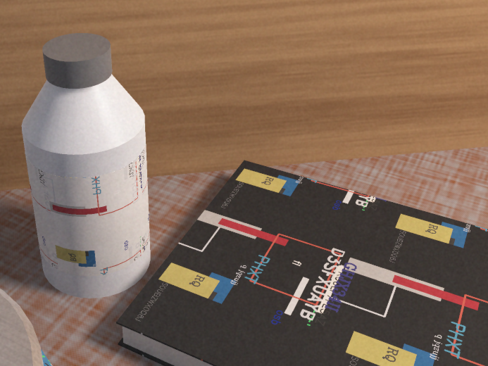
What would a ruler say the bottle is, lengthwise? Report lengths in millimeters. 131 millimetres
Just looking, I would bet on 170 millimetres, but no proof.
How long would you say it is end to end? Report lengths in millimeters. 131 millimetres
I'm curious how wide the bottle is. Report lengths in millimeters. 55 millimetres
